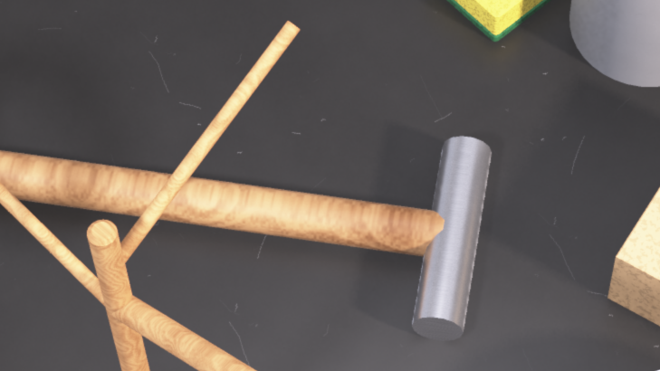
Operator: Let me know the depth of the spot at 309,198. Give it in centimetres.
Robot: approx. 110.8 cm
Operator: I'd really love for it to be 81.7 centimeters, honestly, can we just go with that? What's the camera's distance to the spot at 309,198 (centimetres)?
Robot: approx. 110.8 cm
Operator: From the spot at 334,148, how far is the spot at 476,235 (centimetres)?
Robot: approx. 10.1 cm
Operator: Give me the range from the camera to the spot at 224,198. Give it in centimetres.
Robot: approx. 110.8 cm
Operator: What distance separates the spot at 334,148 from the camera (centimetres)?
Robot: approx. 115.2 cm
